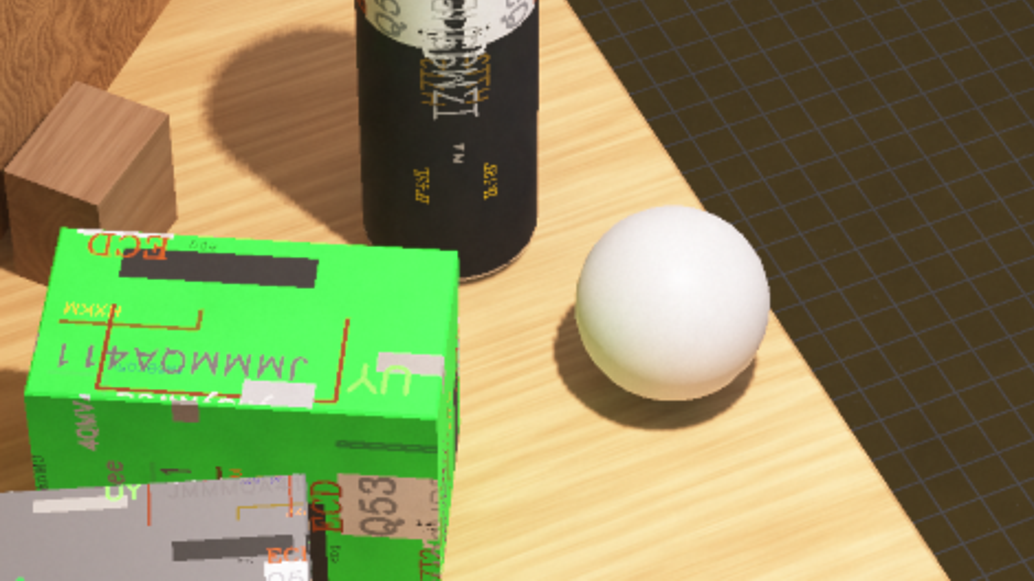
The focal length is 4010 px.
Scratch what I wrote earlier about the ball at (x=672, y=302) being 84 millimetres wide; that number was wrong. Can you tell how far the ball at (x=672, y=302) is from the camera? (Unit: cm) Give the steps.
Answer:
True size ≈ 5.5 cm
Opposite edges: (577, 303), (768, 303)
Apparent size = 768 − 577 = 191 px
Distance = focal length × true size / apparent size = 4010 × 5.5 / 191 = 115.5 cm
